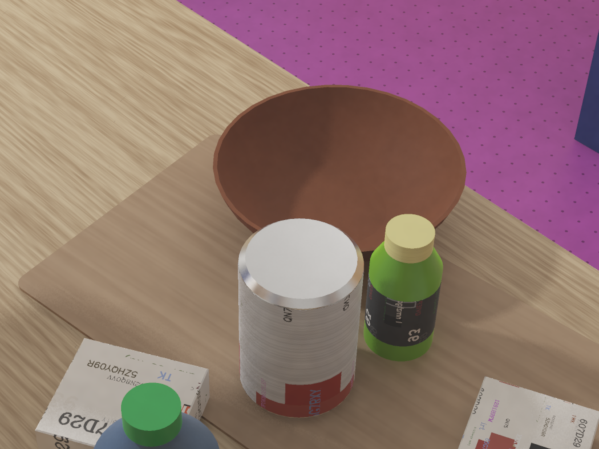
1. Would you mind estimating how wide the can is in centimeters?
around 7.1 centimeters
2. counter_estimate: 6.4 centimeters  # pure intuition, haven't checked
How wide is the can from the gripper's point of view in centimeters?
around 7.1 centimeters
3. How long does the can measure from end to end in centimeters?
around 12.6 centimeters
